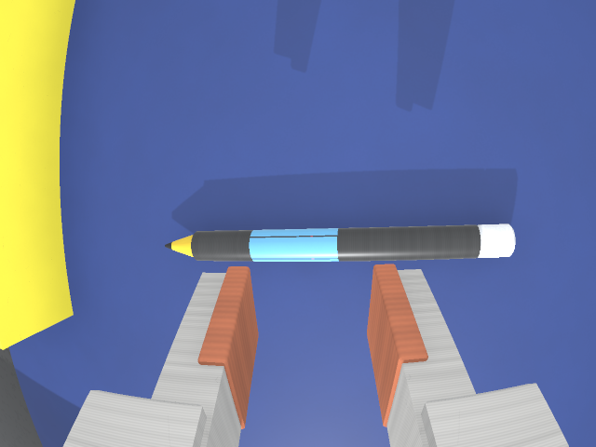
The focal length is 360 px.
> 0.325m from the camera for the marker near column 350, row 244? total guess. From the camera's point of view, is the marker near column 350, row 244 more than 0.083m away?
Yep.
